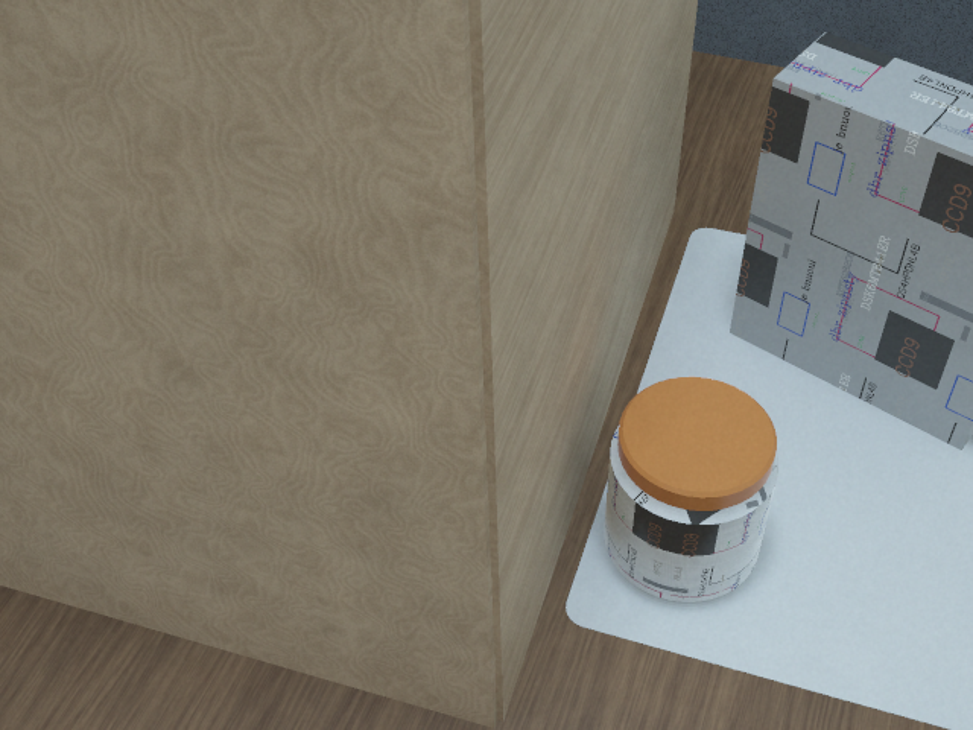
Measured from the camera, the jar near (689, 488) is 60.3 centimetres away.
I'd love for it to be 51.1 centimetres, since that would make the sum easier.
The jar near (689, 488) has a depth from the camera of 60.3 centimetres.
